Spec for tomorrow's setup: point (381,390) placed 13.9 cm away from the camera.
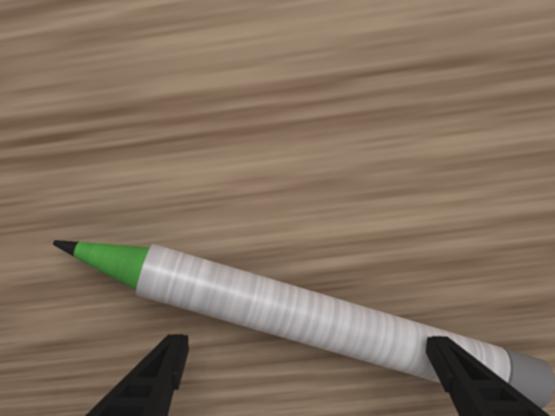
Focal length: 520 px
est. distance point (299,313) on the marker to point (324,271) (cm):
1.7
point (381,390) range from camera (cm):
16.6
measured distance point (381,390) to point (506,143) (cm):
8.5
